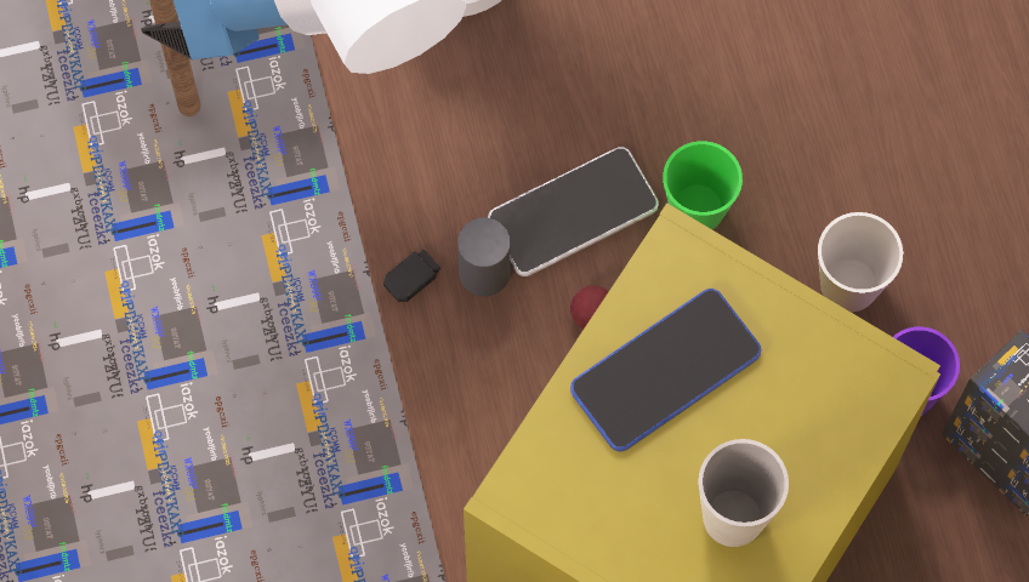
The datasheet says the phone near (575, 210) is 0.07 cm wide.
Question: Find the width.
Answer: About 0.07 m, going by the photo. Is 0.07 cm a typo?

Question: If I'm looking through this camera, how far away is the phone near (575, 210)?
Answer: 2.64 m

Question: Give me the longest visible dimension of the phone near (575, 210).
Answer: 0.13 m

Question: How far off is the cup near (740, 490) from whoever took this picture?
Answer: 2.27 m

